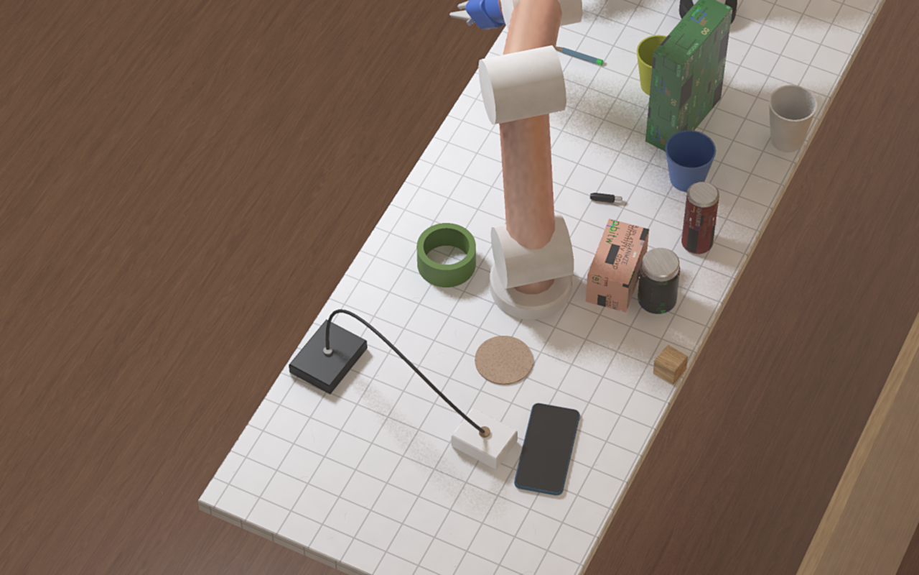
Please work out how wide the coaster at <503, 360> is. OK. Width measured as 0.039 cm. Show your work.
0.039 cm can't be right, so I'll go by the picture.
Distance from the camera ≈ 388.3 cm
Opposite edges: (474, 360), (532, 360)
Span in pixels = 532 − 474 = 58 px
Focal length ≈ 2410 px
True span = distance from the camera × span in pixels / focal length = 388.3 × 58 / 2410 = 9.3 cm
